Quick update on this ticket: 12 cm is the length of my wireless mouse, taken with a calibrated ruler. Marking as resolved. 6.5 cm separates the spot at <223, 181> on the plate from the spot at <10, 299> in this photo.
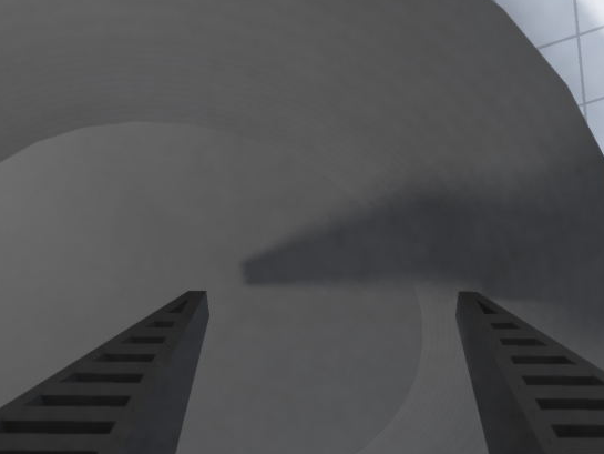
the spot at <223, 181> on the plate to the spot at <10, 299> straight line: 6.5 cm.
